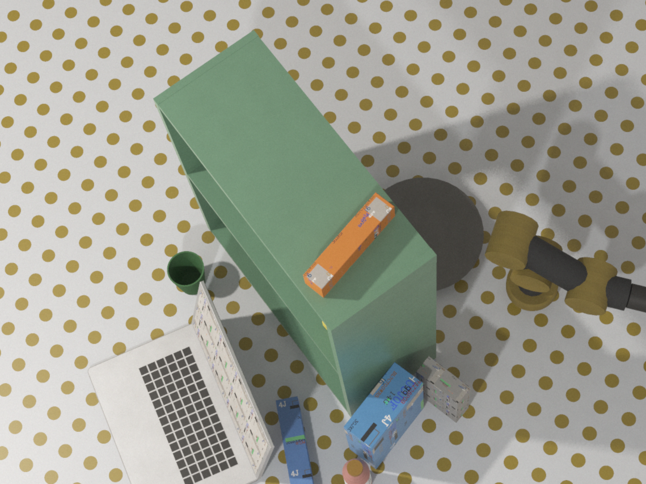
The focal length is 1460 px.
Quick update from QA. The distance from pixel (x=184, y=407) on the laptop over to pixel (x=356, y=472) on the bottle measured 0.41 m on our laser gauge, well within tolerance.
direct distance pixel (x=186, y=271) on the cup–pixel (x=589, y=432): 0.88 m
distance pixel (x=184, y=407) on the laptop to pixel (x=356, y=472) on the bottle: 0.41 m
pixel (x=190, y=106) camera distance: 2.46 m
